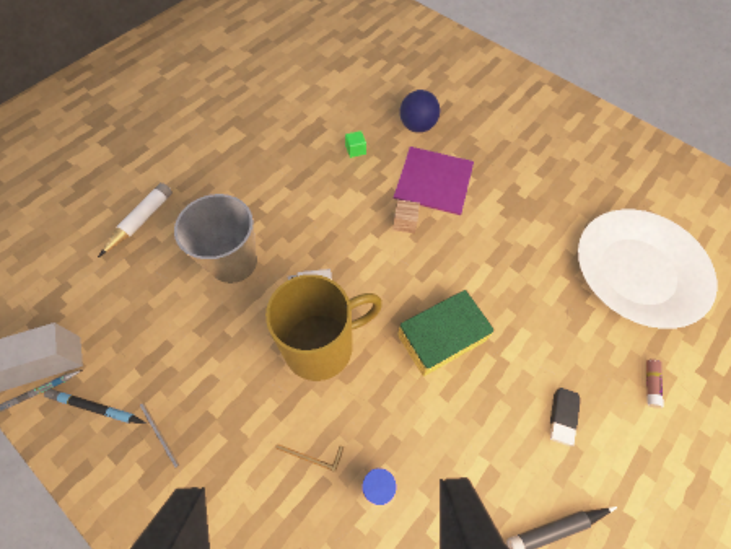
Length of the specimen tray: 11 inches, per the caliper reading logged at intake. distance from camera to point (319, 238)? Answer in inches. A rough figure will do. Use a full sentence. The scene depth at point (319, 238) is 22 inches.
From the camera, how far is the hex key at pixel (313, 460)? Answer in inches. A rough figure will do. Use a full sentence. The hex key at pixel (313, 460) has a depth from the camera of 17 inches.
